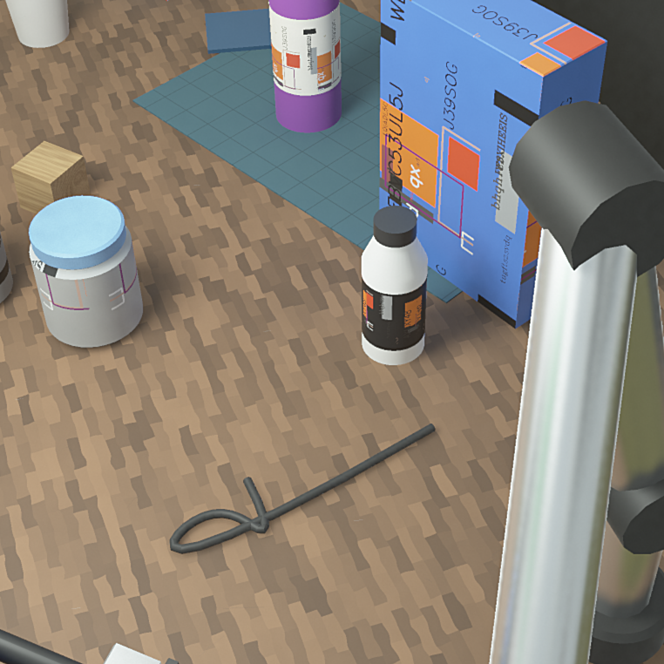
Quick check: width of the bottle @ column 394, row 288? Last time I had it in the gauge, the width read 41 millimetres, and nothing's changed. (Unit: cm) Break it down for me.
Actual span ≈ 4.1 cm (from the question)
No estimate is needed, so the answer is 4.1 cm.
